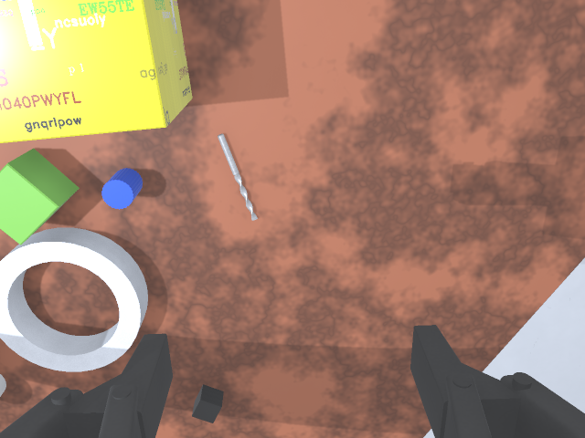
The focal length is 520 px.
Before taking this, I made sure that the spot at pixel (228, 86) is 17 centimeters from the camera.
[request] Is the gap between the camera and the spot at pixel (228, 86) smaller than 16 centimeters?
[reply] No
